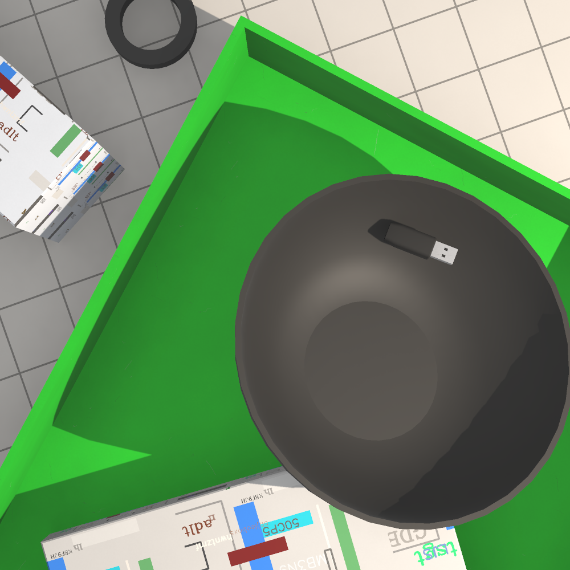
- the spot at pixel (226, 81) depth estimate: 114 cm
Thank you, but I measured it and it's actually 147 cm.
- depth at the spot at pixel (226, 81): 147 cm
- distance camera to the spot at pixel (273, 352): 145 cm
